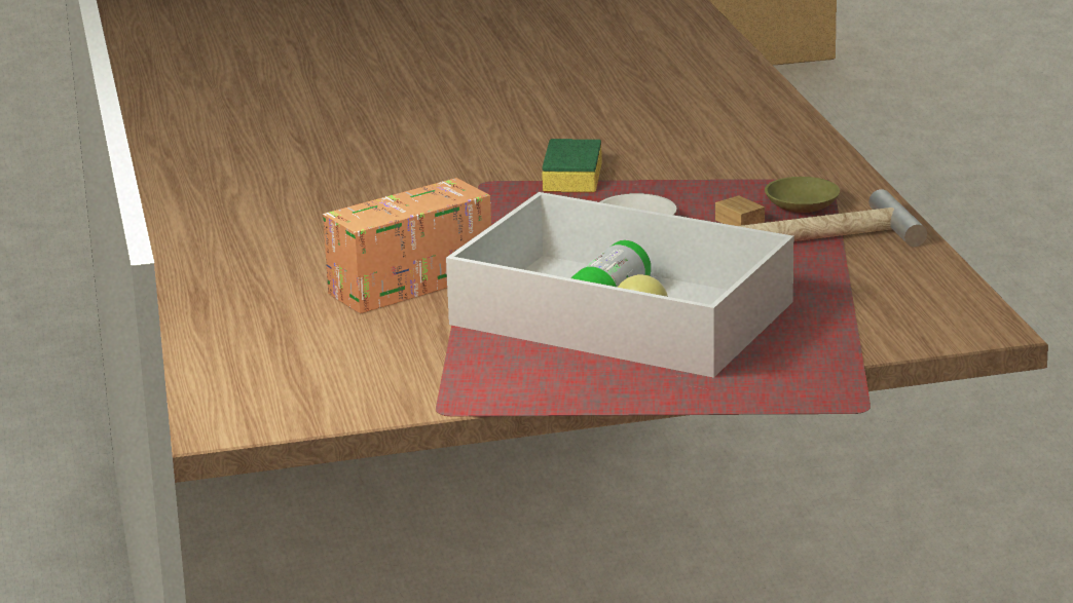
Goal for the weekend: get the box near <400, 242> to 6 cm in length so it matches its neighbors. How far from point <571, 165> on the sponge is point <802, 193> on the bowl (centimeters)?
27 cm
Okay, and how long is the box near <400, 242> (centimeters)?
18 cm
